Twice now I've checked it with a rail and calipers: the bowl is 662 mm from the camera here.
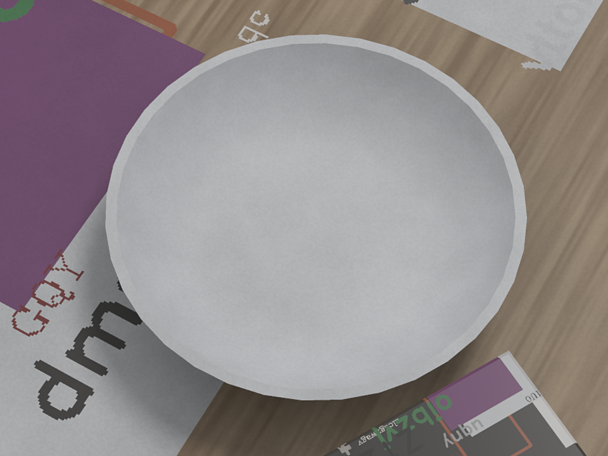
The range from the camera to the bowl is 662 mm.
